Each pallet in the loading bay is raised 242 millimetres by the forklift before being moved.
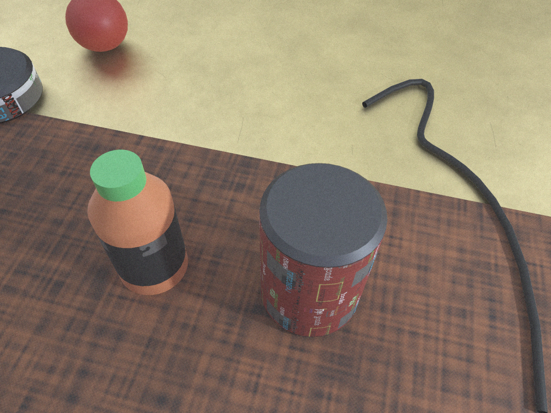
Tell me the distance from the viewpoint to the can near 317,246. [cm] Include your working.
Real span: about 7.0 cm
Edges: (259, 228), (370, 269)
Span in the image = sqrt((370 - 259)^2 + (269 - 228)^2) = 118 px
Focal length: about 460 px
Distance from the camera = focal length * real span / span in the image = 460 * 7.0 / 118 = 27.3 cm
